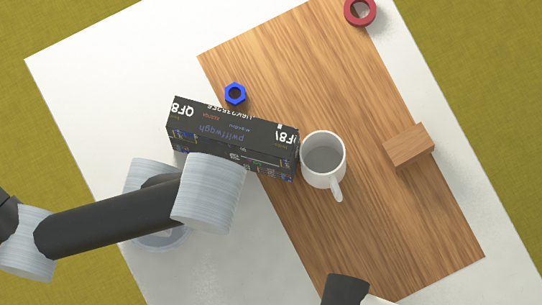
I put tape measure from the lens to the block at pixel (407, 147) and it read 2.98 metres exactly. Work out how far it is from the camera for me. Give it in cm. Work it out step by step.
Depth = 298.0 cm (given)
So the depth is 298.0 cm.
